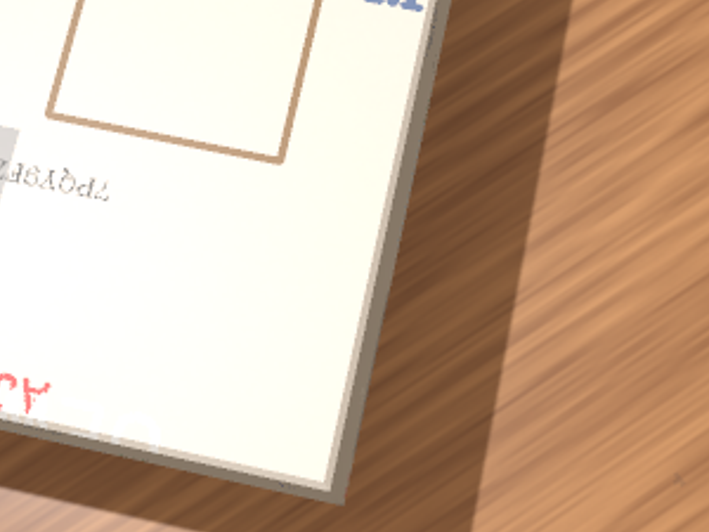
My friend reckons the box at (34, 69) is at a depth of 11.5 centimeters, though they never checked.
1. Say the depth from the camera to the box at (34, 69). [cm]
roughly 14.7 cm
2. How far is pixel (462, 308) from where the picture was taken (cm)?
roughly 19.4 cm
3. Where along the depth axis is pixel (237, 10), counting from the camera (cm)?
roughly 14.8 cm
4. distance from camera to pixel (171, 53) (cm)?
roughly 14.7 cm
